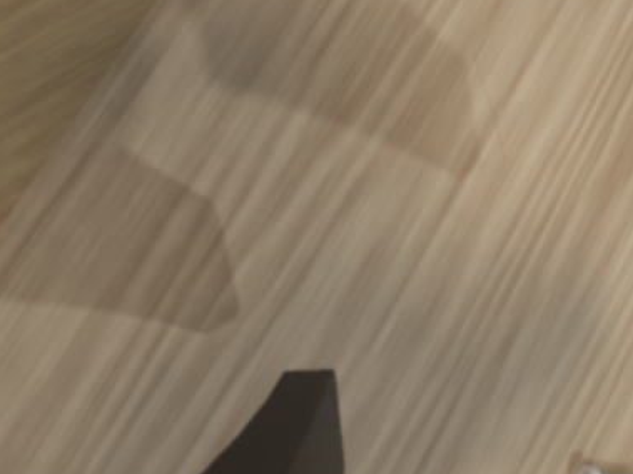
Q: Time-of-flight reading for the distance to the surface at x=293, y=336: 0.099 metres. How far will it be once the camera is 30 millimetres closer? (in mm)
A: It works out to 69 millimetres.
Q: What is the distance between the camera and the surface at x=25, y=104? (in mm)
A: 89 millimetres.
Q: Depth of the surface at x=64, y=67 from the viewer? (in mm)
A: 89 millimetres.
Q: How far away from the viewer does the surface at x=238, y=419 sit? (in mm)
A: The camera is 99 millimetres from the surface at x=238, y=419.
